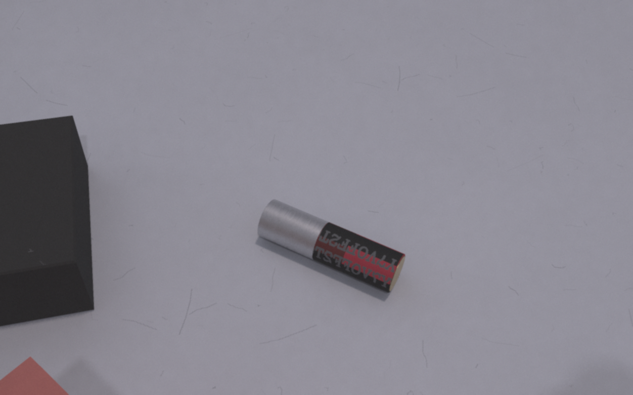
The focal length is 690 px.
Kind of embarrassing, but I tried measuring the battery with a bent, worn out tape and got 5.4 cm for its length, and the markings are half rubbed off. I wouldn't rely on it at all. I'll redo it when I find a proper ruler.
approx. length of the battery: 6.6 cm
